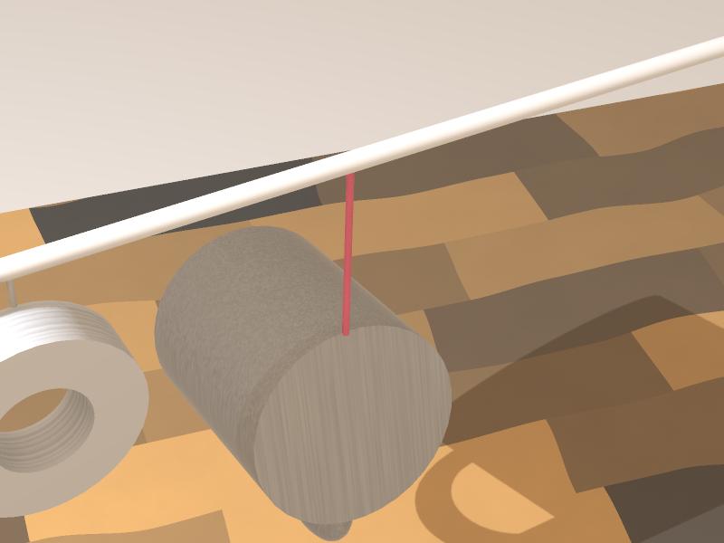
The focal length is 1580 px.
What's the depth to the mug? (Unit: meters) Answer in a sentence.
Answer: The mug has a depth from the camera of 0.53 metres.
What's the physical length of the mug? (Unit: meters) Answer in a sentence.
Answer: Along its longest axis, the mug measures 0.12 metres.
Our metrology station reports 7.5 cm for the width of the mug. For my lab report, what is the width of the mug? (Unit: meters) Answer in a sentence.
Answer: In reality, the mug is 0.075 metres wide.
